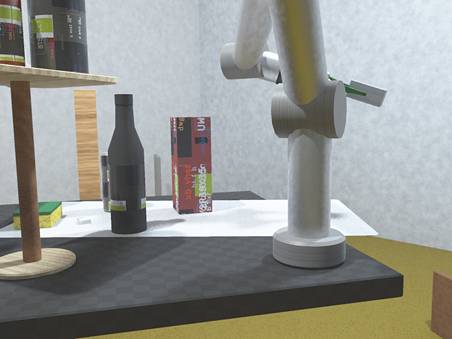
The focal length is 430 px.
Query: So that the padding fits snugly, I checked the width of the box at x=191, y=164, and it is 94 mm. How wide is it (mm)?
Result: 94 mm
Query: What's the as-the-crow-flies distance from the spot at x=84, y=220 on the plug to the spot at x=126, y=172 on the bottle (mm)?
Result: 182 mm
